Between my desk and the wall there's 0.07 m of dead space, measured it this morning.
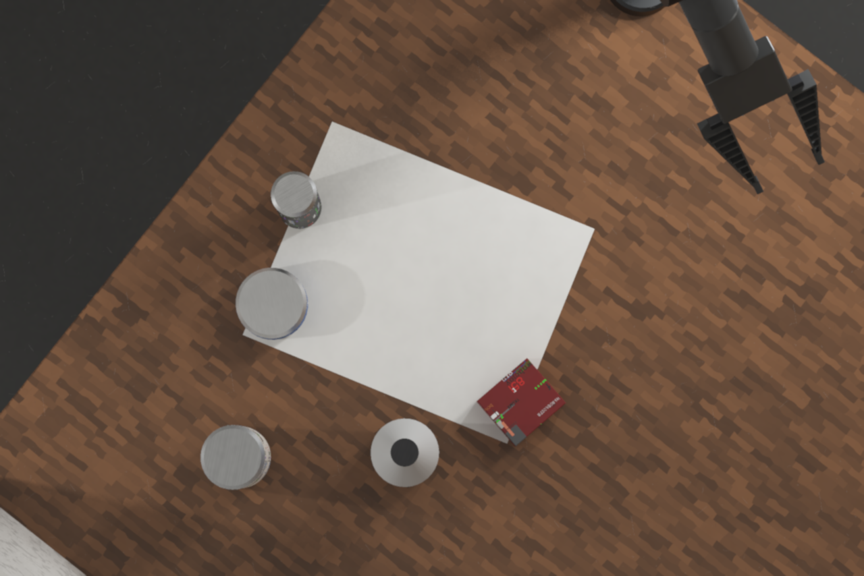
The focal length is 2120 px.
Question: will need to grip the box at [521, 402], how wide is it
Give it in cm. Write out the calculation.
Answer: Depth ≈ 252.6 cm
Edges: (495, 424), (546, 380)
Apparent size = √((546 − 495)² + (424 − 380)²) = 67 px
Actual size = depth × apparent size ÷ focal length = 252.6 × 67 ÷ 2120 = 8.0 cm
